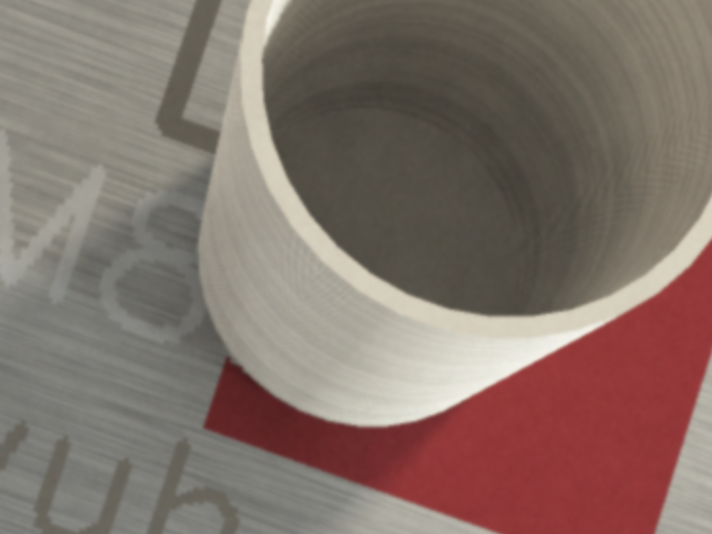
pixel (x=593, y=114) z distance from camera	123 centimetres
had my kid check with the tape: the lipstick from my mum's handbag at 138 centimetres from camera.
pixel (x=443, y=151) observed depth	127 centimetres
